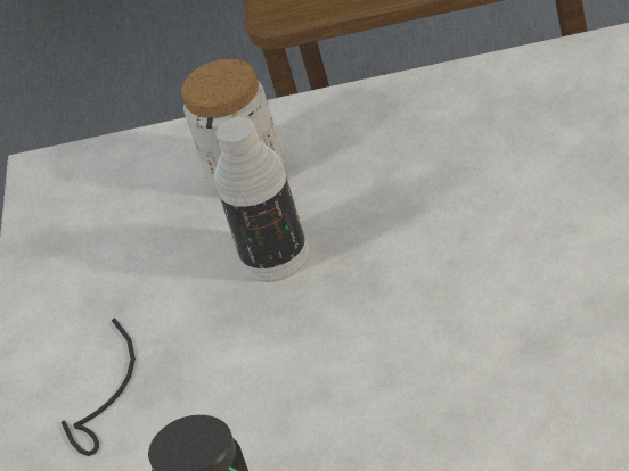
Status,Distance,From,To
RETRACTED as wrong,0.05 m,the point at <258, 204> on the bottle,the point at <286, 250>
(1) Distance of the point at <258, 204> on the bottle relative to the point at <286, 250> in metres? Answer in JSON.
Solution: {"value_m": 0.06}
